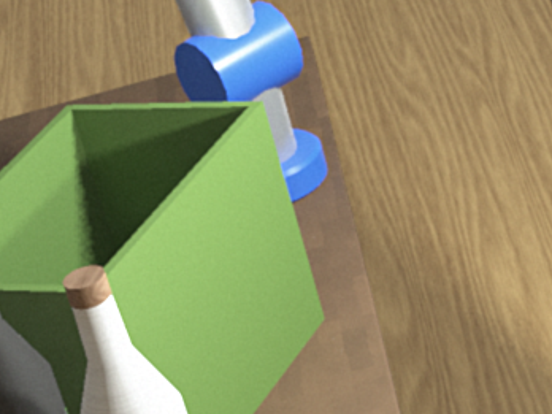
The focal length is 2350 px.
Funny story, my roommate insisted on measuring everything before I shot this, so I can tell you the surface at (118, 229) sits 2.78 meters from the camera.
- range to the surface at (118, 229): 2.78 meters
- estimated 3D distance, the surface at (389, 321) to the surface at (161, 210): 2.1 meters
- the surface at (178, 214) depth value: 2.45 meters
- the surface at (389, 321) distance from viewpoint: 4.49 meters
